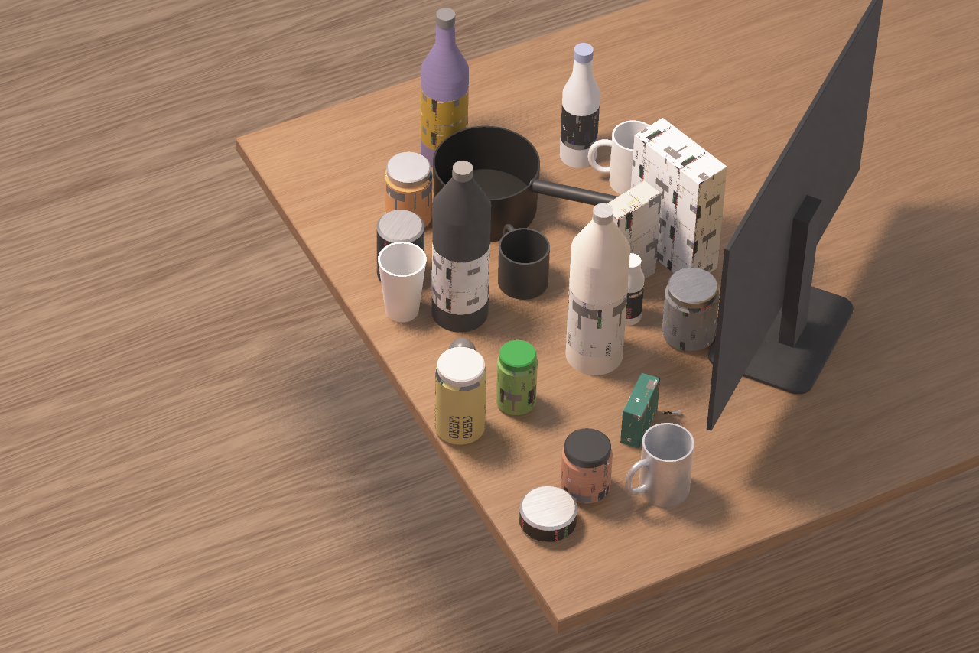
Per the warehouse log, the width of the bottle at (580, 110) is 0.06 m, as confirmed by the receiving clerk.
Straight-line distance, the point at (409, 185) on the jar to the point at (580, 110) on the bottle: 0.32 m.
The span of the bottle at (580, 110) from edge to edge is 0.06 m.
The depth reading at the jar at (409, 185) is 5.45 m.
